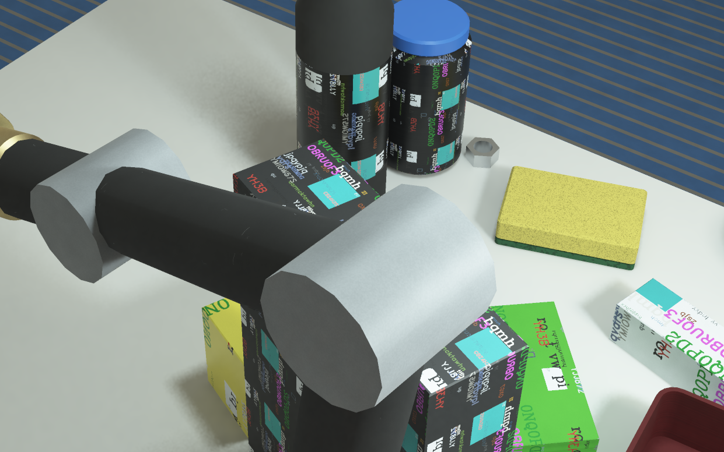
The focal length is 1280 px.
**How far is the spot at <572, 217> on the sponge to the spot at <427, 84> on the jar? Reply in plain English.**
Just about 16cm.

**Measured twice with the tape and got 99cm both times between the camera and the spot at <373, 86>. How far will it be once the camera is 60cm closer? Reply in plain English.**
That would be 39cm.

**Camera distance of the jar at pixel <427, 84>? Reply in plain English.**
104.7cm from the camera.

